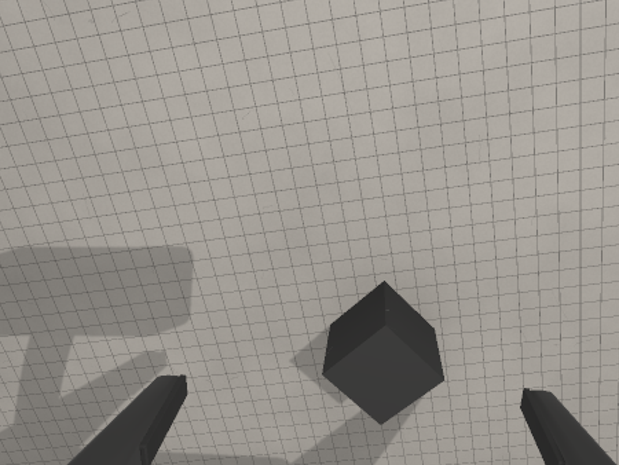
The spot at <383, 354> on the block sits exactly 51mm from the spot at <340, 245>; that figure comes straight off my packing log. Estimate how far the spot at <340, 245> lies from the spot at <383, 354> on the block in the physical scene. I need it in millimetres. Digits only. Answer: 51
